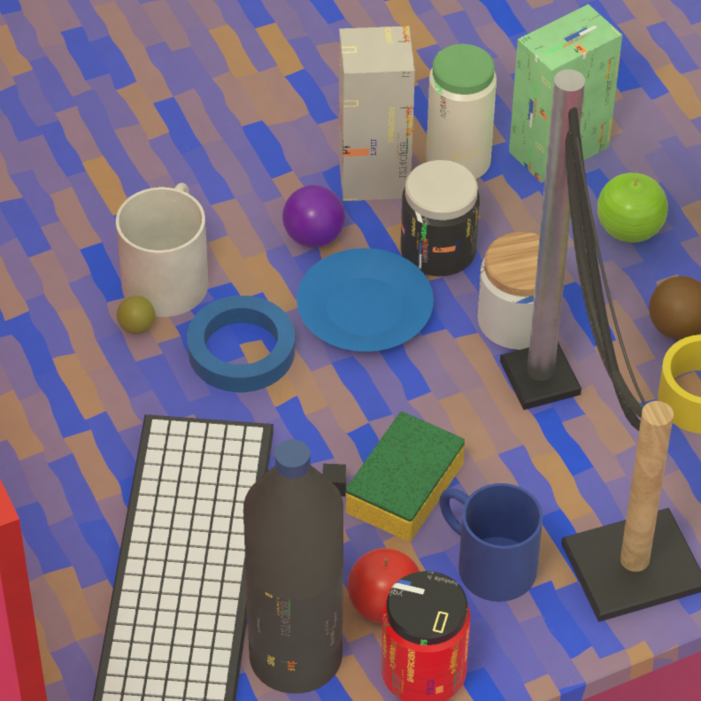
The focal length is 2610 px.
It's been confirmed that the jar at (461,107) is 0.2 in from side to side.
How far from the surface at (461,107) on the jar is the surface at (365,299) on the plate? approximately 0.8 feet
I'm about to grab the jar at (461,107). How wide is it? Roughly 0.2 feet. The 0.2 in figure must have the wrong number or unit.
